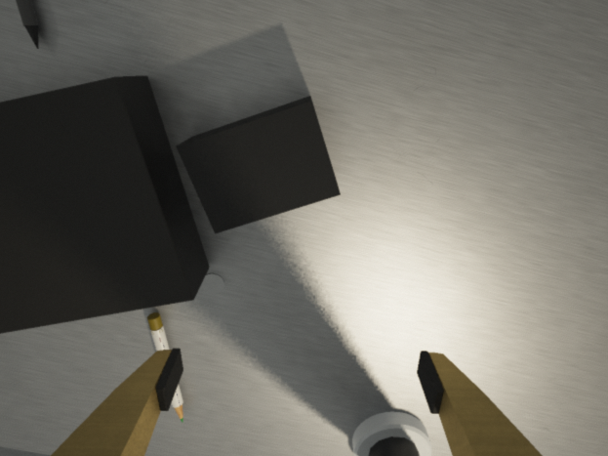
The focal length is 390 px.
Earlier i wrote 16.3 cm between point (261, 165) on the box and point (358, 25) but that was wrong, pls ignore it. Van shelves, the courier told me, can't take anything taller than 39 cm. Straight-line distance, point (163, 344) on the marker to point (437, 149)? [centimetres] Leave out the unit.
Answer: 32.7
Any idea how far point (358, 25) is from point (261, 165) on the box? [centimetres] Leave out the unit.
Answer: 13.2
